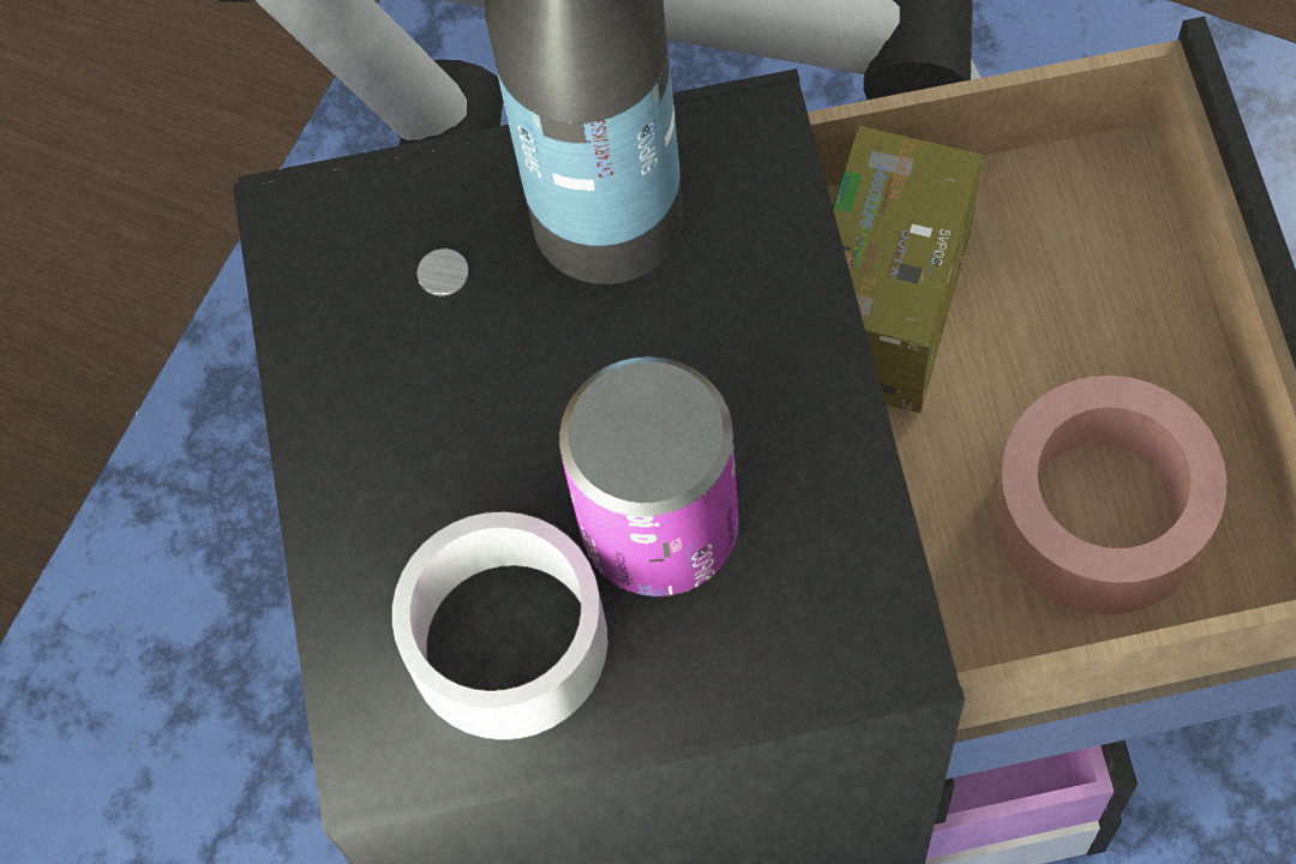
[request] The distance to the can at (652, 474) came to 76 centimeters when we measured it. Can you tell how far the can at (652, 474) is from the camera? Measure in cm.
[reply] Using the given value, 76 cm.
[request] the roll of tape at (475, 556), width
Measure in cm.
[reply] 7.4 cm
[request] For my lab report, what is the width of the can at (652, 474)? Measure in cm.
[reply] 5.8 cm
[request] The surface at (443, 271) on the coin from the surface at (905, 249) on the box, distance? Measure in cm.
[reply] Straight line: 19 cm.
